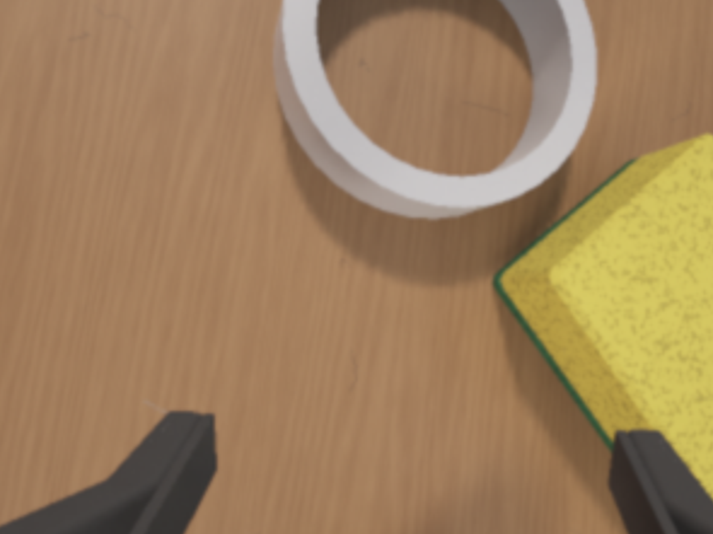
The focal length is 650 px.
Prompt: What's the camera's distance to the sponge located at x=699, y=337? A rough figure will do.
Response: 17 cm

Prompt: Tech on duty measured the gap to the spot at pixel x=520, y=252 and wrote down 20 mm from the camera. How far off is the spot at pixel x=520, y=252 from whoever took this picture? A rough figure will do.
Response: That 20 mm doesn't fit this picture. I'd estimate 20 cm.

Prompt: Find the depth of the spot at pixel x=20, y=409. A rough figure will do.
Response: 17 cm

